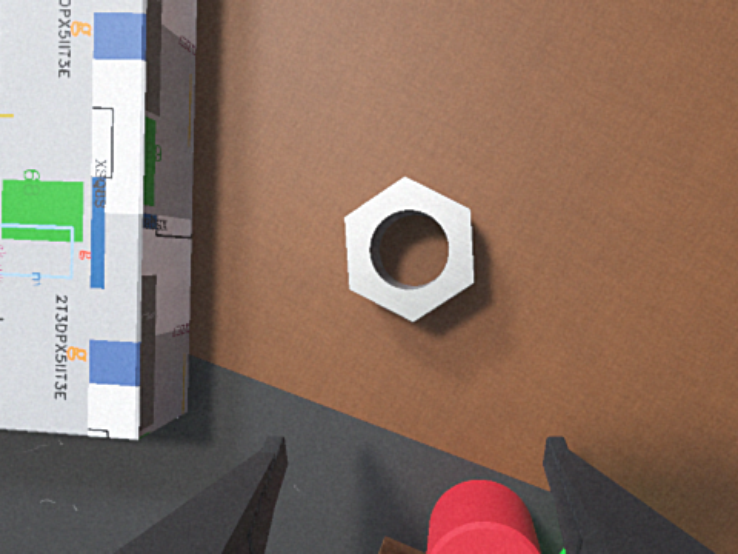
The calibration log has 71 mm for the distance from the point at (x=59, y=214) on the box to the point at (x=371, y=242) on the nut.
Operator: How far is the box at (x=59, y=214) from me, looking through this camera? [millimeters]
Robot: 119 mm
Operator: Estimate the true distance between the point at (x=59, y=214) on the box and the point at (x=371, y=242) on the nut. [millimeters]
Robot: 71 mm
